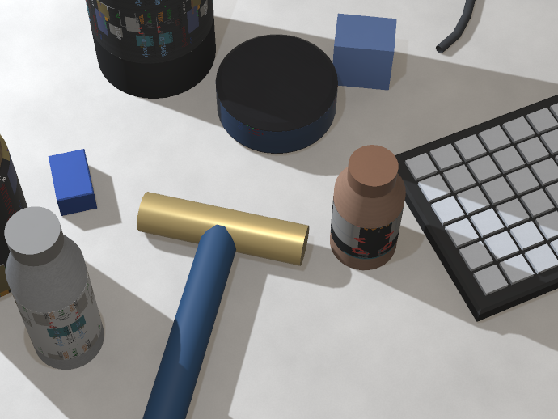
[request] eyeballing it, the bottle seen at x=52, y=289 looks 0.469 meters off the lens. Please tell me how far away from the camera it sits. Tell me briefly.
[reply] I'd say 0.64 meters.
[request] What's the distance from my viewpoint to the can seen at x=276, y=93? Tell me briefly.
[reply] Estimated at 0.793 meters.
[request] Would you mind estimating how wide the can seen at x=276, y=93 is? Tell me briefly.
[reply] Close to 0.083 meters.
